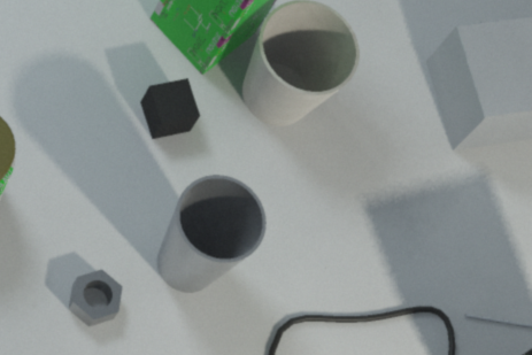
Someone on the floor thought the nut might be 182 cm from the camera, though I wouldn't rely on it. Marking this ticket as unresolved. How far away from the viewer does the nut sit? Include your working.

True size ≈ 4.4 cm
Opposite edges: (74, 280), (116, 315)
Size in pixels = √((116 - 74)² + (315 - 280)²) = 55 px
Focal length ≈ 1960 px
Depth = focal length × true size / size in pixels = 1960 × 4.4 / 55 = 156.8 cm
